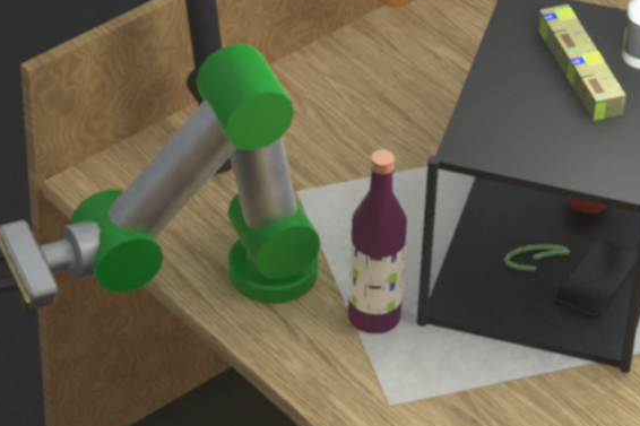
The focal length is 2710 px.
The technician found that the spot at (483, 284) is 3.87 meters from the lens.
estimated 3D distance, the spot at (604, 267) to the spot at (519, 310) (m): 0.15
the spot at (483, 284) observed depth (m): 3.87
